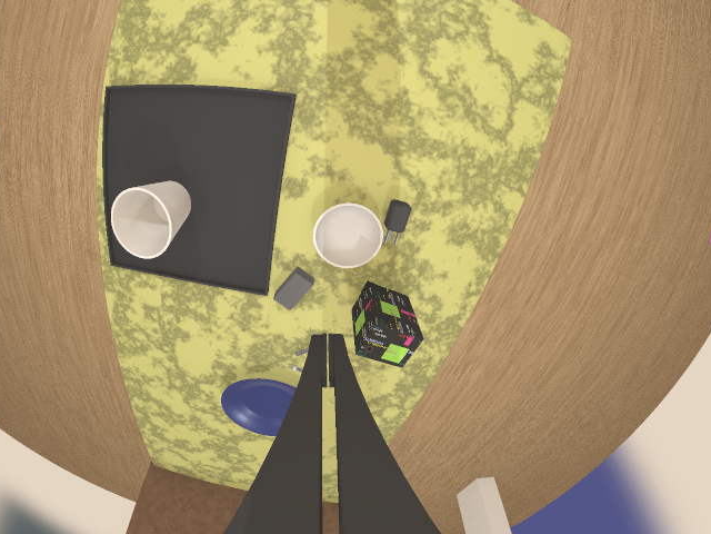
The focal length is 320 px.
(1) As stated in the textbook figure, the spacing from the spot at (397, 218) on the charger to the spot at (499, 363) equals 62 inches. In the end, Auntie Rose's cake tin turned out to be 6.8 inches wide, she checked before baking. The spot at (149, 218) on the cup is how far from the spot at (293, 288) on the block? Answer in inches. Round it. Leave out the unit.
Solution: 8
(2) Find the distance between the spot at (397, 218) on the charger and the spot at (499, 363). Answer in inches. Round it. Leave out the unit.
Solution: 62
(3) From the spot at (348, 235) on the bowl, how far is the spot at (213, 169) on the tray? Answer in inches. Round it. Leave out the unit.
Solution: 7
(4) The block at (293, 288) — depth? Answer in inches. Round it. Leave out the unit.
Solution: 16
